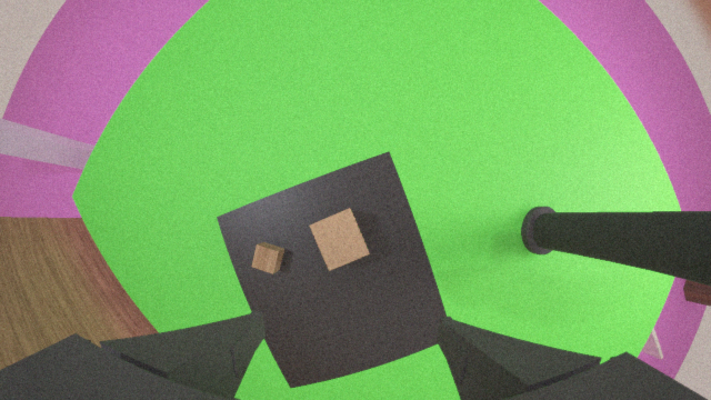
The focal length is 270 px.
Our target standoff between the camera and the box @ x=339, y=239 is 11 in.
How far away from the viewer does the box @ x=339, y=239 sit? Roughly 13.1 in.
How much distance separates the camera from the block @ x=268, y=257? Roughly 14.9 in.
